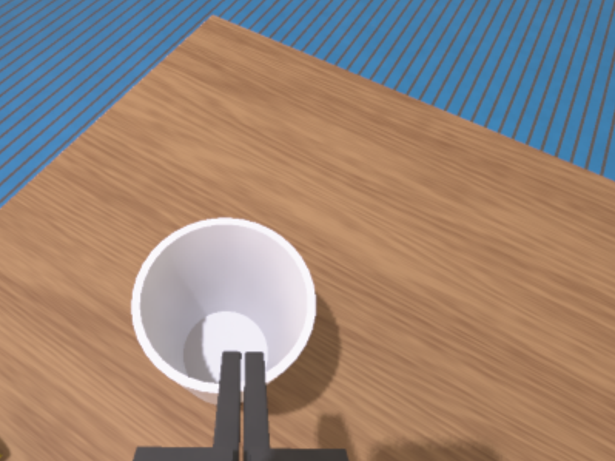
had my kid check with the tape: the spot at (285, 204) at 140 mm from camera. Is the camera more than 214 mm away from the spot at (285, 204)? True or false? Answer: False.
